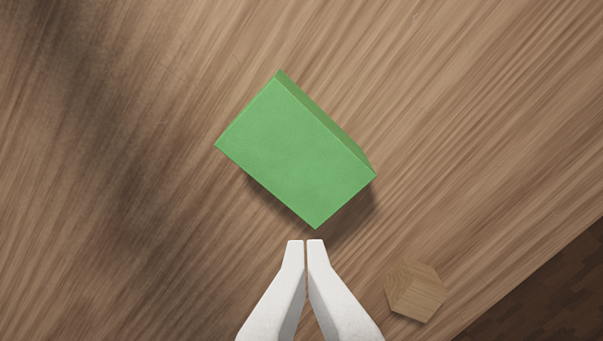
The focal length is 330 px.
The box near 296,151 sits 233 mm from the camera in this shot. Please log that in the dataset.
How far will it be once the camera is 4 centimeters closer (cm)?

19.3 centimeters.

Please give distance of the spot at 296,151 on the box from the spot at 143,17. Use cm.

Approximately 16.3 centimeters.

